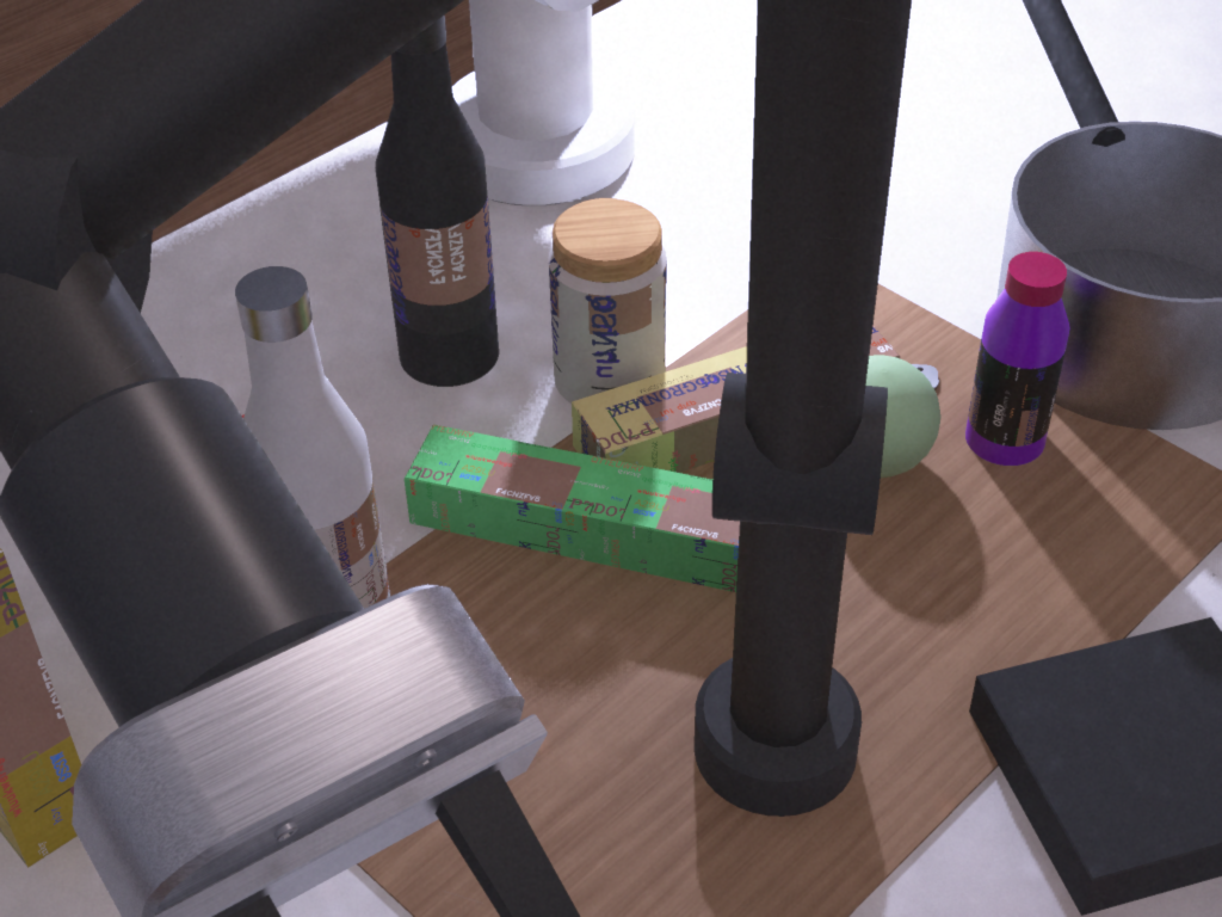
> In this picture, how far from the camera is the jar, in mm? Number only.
964
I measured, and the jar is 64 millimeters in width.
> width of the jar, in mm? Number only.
64
